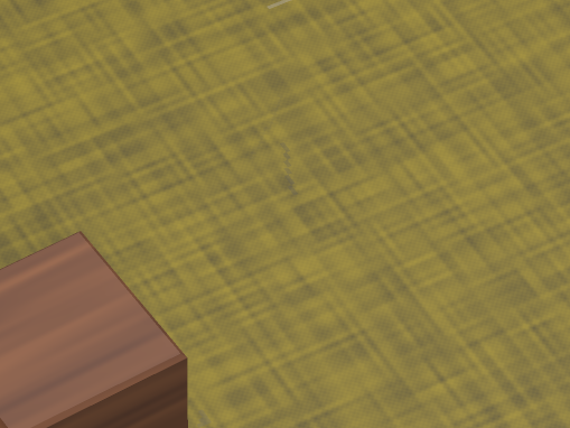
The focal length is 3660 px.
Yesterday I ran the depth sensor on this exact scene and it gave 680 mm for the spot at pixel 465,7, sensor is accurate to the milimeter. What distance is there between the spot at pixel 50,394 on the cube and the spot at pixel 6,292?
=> 23 mm
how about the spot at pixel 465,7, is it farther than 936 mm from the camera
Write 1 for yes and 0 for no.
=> 0
